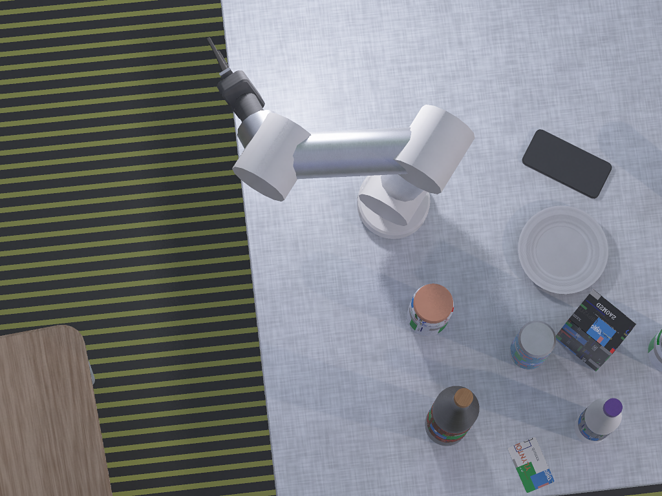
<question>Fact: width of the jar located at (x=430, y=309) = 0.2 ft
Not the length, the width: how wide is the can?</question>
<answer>0.2 ft</answer>
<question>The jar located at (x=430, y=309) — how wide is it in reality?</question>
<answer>0.2 ft</answer>
